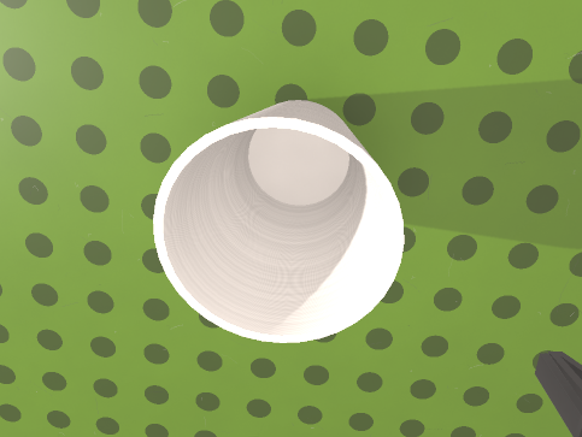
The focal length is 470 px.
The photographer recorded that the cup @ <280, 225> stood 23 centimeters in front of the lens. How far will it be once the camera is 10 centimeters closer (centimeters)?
13 centimeters.
